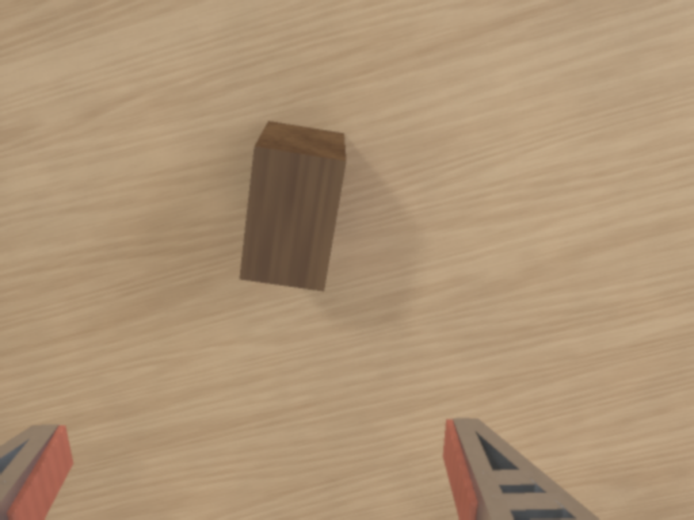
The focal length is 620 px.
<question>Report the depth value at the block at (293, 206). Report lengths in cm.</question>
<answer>15.2</answer>
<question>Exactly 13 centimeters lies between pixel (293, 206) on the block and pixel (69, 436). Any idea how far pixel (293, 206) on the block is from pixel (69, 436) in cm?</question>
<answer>13</answer>
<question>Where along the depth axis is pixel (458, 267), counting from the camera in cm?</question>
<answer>19.5</answer>
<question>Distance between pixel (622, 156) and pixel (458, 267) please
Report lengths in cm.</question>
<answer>5.8</answer>
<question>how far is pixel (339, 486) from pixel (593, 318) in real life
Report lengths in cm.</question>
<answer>10.8</answer>
